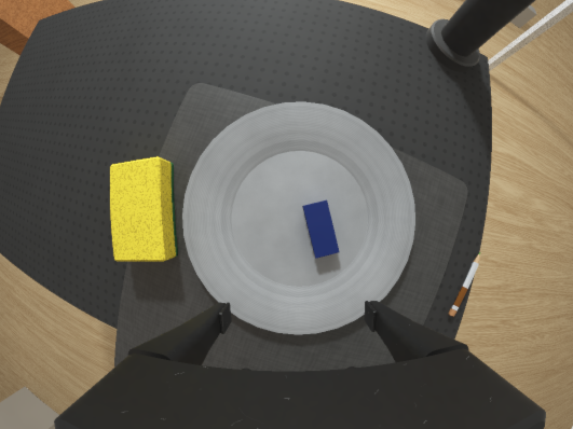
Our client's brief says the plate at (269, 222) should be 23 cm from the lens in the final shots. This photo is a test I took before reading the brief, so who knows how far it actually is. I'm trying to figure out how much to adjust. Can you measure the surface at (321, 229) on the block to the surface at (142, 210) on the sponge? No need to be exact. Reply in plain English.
I get 19 cm.
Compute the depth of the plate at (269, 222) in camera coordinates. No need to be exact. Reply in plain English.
Close to 28 cm.
